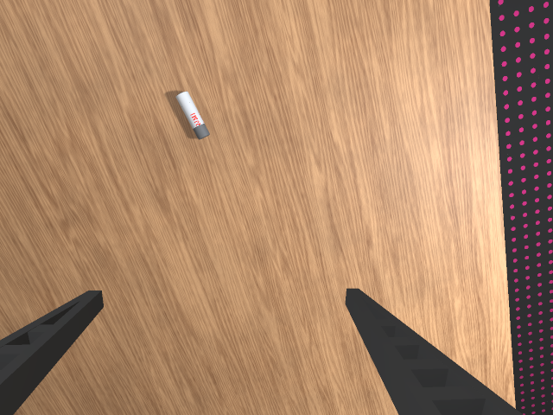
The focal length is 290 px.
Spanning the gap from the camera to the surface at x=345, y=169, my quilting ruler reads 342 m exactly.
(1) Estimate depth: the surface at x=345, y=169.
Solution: It looks closer to 342 mm, so I'd double-check that 342 m.
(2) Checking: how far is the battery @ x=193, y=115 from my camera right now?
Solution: 310 mm.
